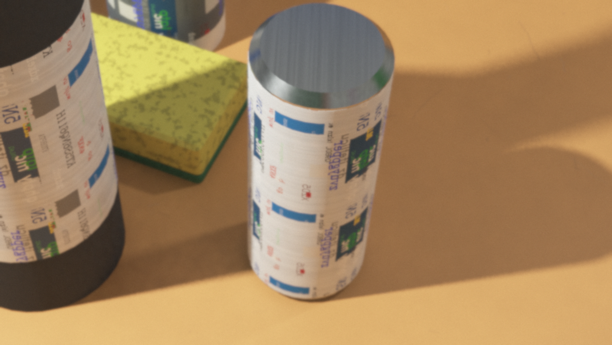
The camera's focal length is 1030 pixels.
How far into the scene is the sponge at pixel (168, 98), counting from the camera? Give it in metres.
The distance from the camera to the sponge at pixel (168, 98) is 0.493 m.
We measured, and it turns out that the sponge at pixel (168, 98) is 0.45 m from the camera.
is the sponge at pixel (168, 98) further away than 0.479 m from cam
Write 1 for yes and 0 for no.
0
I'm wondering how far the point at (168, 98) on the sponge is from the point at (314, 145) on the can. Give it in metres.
The Euclidean distance from the point at (314, 145) on the can to the point at (168, 98) on the sponge measures 0.129 m.
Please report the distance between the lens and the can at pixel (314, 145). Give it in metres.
The can at pixel (314, 145) sits 0.34 m from the camera.
